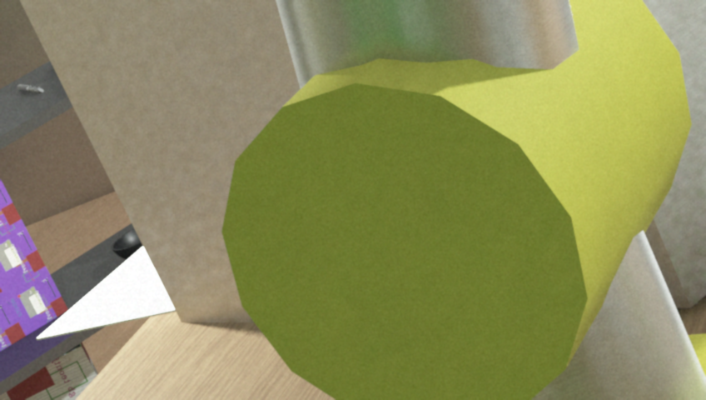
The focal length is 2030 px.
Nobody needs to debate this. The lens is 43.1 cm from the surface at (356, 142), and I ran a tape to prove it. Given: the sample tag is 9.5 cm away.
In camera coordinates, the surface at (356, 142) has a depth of 43.1 cm.
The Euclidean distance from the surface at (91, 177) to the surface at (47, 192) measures 8.7 cm.
